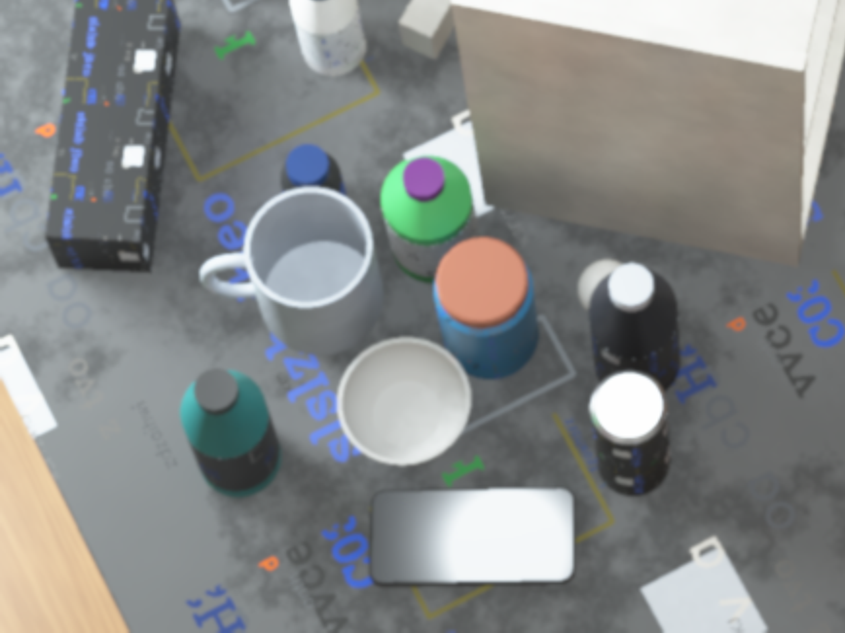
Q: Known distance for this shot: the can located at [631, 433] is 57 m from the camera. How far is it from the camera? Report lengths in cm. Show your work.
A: 57 m can't be right, so I'll go by the picture.
Physical size ≈ 5.2 cm
Opposite edges: (594, 434), (668, 434)
Apparent size = 668 - 594 = 74 px
Focal length ≈ 4380 px
Distance from the camera = focal length × physical size / apparent size = 4380 × 5.2 / 74 = 307.8 cm
